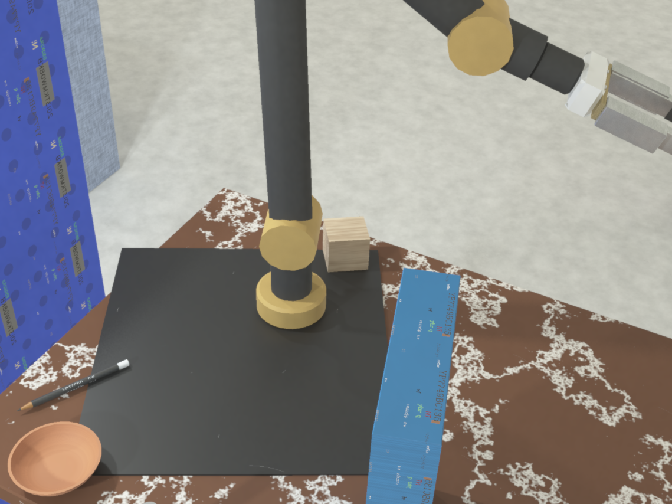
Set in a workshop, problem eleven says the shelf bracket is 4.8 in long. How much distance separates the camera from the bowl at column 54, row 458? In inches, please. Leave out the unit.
40.4
